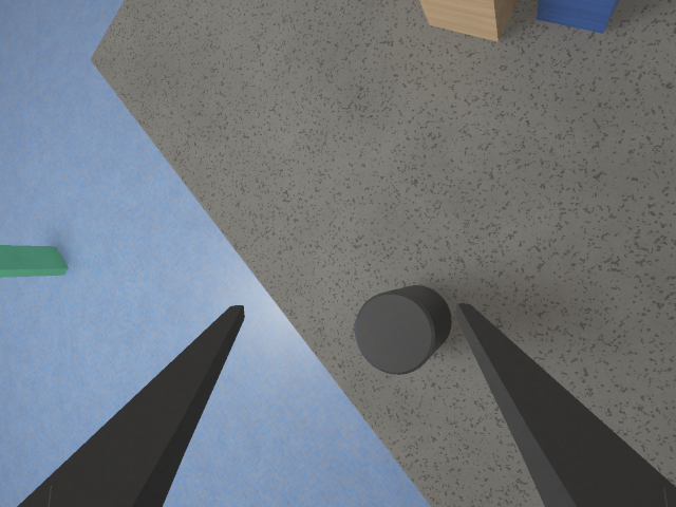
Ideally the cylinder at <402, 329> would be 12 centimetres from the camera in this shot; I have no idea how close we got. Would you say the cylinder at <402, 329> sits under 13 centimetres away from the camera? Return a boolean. false
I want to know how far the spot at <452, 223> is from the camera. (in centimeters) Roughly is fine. 19 centimetres
